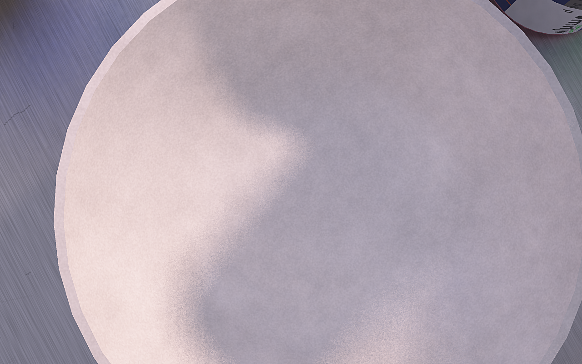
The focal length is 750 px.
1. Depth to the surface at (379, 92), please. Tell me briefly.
It's roughly 27 centimetres from the lens.
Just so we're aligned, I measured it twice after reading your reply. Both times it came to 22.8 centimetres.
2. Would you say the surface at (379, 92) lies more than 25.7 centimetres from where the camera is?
no
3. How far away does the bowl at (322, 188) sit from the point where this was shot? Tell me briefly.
23 centimetres.
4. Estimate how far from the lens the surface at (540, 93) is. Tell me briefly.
19.7 centimetres.
